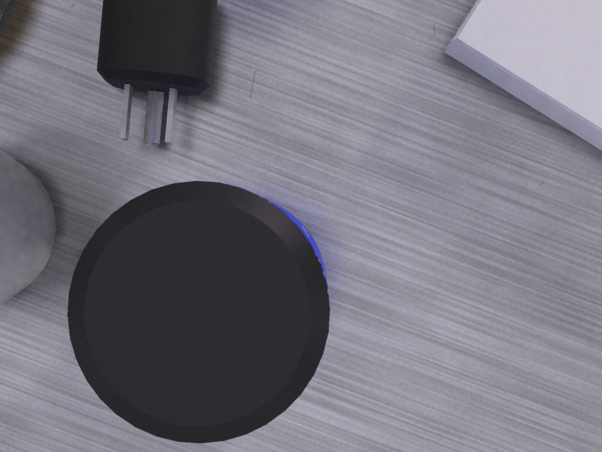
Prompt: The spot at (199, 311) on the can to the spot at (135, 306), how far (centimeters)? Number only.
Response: 1.3

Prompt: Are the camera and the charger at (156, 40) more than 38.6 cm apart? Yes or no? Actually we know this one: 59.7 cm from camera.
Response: Yes.

